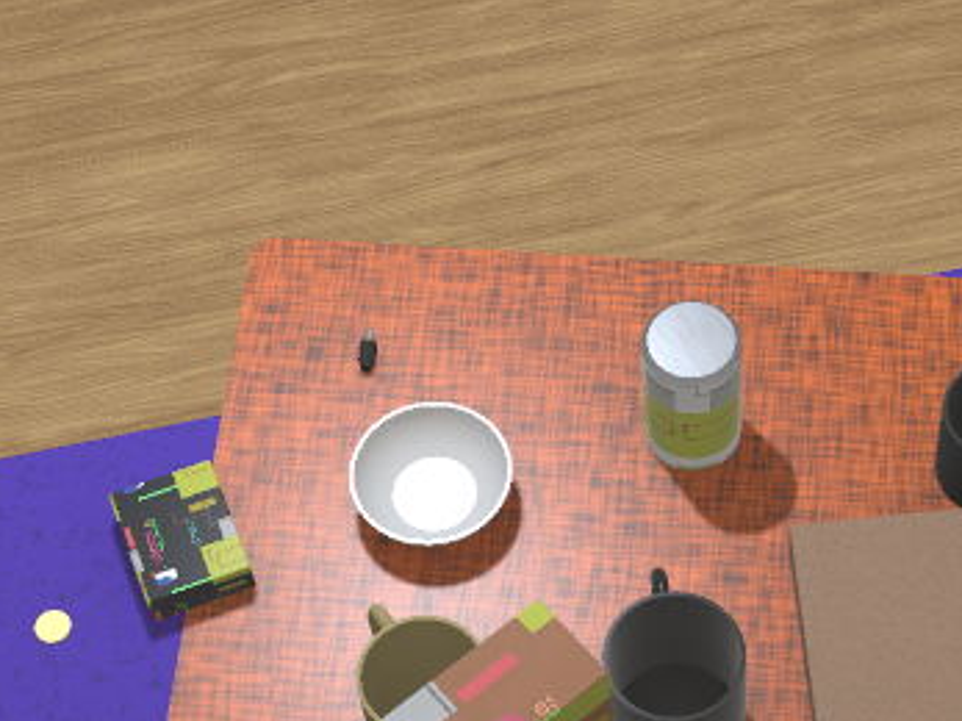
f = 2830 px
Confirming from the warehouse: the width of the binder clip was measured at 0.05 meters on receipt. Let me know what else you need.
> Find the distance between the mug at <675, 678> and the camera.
roughly 1.87 meters
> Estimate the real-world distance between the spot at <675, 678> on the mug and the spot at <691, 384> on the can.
roughly 0.19 meters
